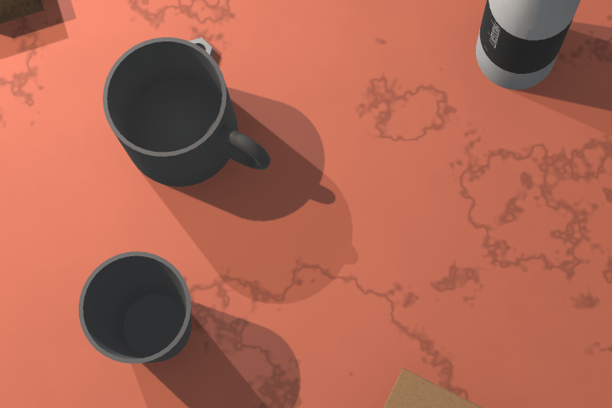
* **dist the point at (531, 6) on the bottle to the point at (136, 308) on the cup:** 14.1 inches
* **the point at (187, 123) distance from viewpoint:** 42.4 inches
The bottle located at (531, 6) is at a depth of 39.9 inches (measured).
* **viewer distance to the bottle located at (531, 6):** 39.9 inches
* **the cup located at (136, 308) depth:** 45.3 inches
